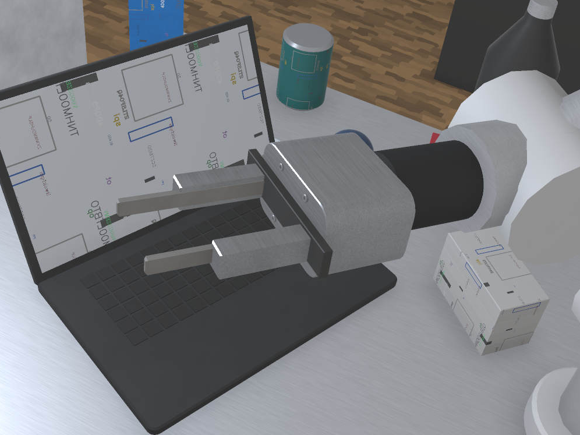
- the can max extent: 13 cm
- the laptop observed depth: 91 cm
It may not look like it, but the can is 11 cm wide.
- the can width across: 11 cm
